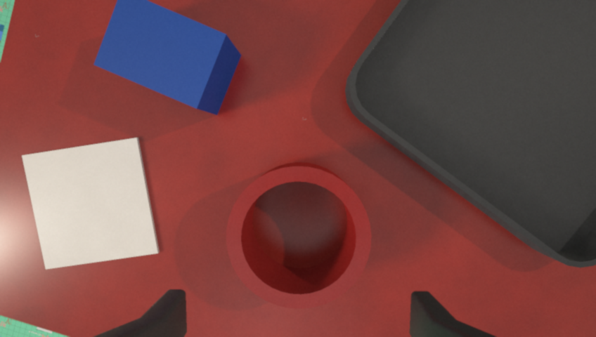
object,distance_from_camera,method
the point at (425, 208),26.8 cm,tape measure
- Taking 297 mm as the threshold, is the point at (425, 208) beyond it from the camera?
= No
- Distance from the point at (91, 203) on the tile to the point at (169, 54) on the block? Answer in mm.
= 143
